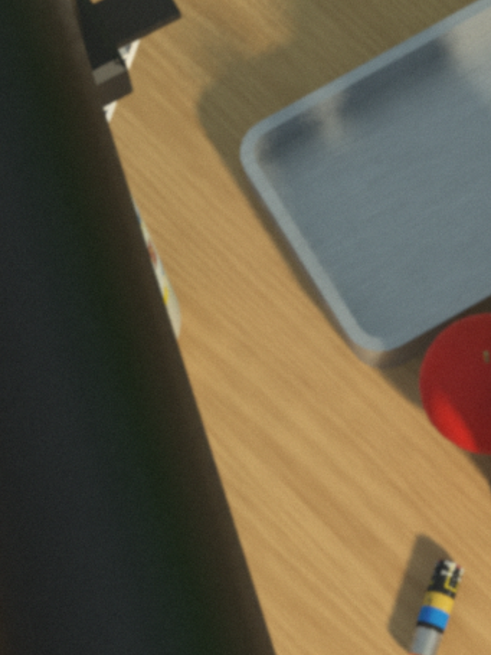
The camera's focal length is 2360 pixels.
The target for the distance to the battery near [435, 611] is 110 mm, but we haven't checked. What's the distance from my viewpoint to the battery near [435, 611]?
1172 mm
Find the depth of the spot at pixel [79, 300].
538 mm
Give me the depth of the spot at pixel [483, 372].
1160 mm
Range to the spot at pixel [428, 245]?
1258 mm
